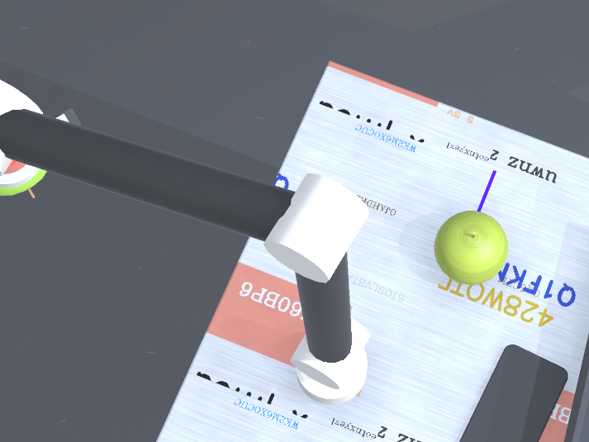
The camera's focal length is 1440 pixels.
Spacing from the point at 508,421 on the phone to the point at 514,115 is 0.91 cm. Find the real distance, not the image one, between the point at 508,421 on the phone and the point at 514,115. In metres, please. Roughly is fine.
0.91 cm can't be right. It looks like about 0.91 meters.
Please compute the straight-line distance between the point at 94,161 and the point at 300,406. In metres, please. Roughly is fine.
0.43 meters
